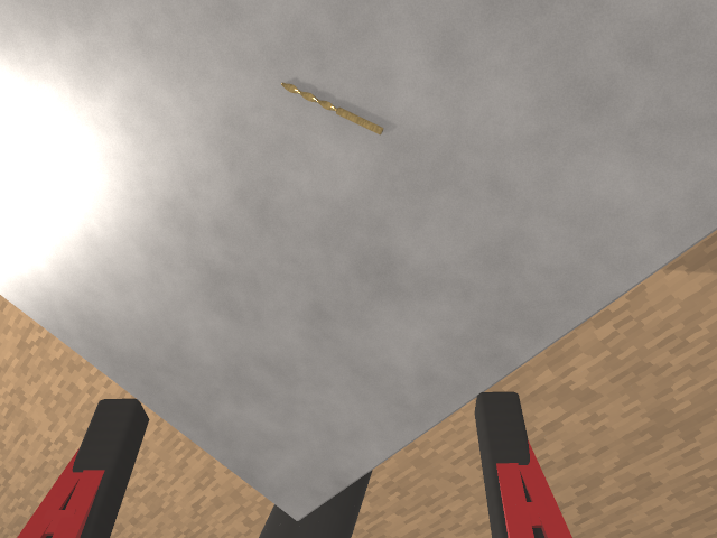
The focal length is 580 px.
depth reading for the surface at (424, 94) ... 0.279 meters
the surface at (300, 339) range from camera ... 0.37 meters
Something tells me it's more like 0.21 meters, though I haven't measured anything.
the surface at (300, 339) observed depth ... 0.37 meters
